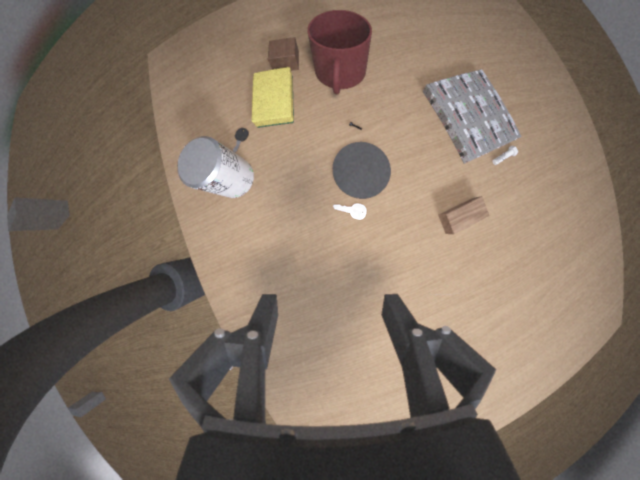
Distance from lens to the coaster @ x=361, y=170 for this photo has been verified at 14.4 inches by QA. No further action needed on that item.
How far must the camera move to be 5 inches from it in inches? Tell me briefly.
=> That comes to 9.4 inches.
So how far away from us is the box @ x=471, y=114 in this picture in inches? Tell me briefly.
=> 12.7 inches from the camera.
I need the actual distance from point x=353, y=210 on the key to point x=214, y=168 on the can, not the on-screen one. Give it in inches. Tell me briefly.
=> Straight line: 8.1 inches.
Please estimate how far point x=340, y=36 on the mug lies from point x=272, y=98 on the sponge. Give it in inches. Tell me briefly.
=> Straight line: 6.3 inches.
